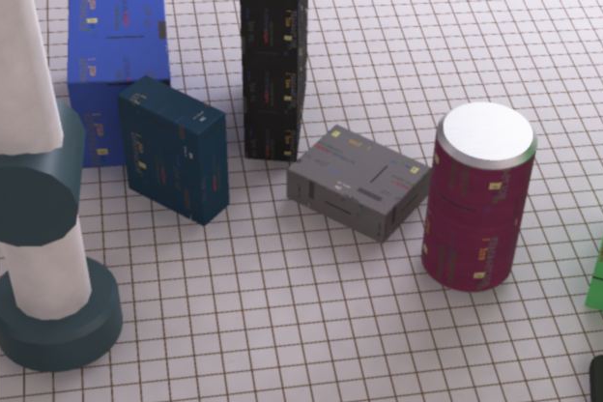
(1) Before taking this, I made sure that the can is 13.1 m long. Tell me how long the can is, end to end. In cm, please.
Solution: About 13.1 cm, going by the photo. Is 13.1 m a typo?
